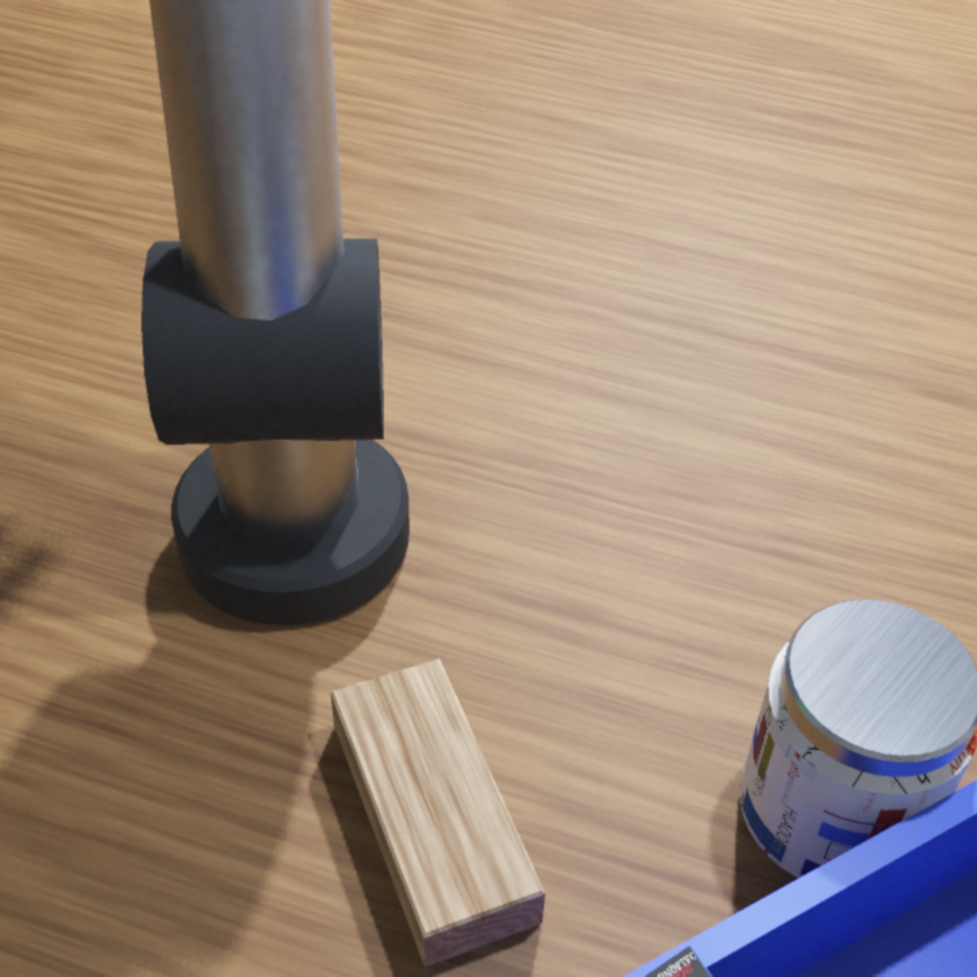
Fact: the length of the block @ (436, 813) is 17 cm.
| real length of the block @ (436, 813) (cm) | 17 |
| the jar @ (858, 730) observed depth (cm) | 71.4 |
